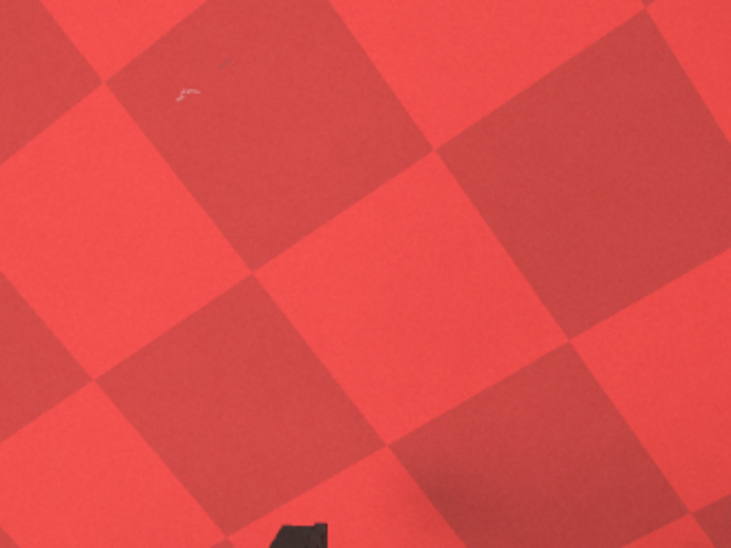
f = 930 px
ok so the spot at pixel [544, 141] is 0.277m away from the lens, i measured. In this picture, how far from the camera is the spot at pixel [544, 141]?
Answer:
That's 0.277m.
